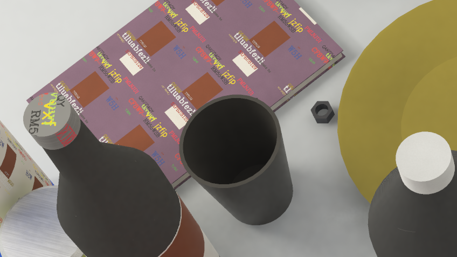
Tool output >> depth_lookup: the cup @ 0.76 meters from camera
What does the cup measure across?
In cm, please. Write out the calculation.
Distance from the camera ~ 76.0 cm, as given
Edges: (209, 193), (278, 120)
Apparent span = sqrt((278 - 209)**2 + (193 - 120)**2) = 100 px
Focal length ~ 1420 px
True span = distance from the camera * apparent span / focal length = 76.0 * 100 / 1420 = 5.4 cm
